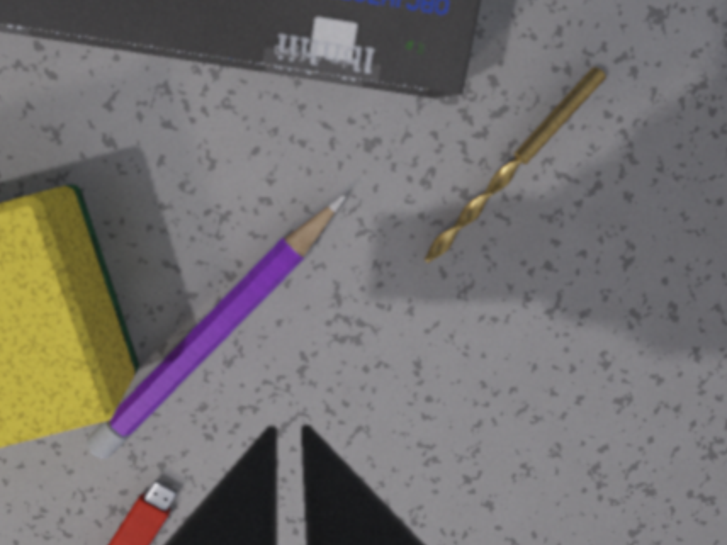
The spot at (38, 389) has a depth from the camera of 0.165 m.
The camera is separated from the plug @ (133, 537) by 0.209 m.
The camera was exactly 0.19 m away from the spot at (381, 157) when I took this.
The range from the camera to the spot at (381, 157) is 0.19 m.
